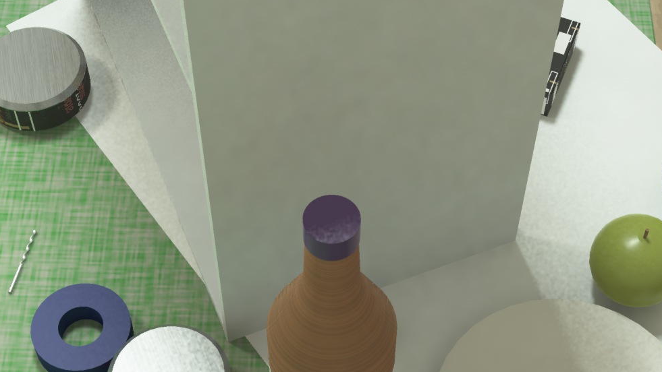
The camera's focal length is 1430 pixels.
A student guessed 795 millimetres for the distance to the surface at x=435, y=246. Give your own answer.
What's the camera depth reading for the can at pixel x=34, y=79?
1122 millimetres
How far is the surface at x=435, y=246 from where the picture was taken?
1039 millimetres
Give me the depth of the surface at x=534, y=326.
1025 millimetres
